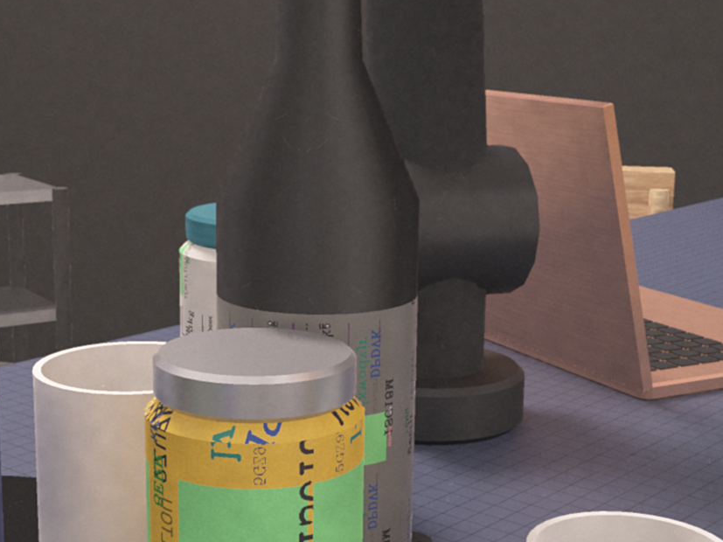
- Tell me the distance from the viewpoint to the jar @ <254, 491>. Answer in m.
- Estimated at 0.412 m.
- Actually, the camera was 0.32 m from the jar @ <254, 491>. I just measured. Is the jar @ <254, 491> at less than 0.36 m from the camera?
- Yes.
